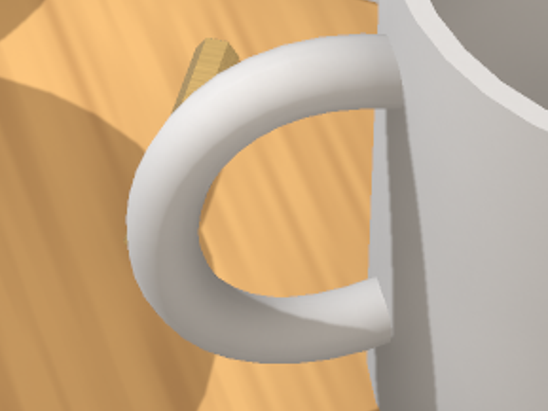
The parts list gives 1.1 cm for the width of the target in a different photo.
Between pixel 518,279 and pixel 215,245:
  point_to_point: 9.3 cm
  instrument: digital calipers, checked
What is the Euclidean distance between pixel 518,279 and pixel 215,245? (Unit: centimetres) Straight line: 9.3 cm.
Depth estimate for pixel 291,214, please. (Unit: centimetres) That's 50.7 cm.
